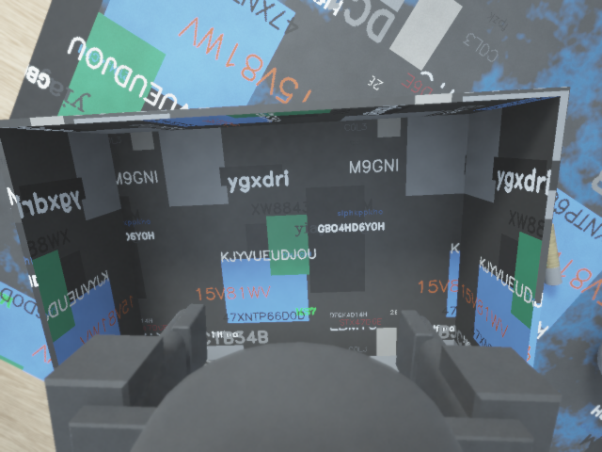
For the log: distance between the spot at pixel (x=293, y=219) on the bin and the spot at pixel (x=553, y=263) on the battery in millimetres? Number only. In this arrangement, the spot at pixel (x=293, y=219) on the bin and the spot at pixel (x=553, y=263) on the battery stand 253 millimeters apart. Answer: 253
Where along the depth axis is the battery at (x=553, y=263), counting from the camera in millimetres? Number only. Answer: 315
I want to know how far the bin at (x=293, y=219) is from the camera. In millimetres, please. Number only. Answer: 324
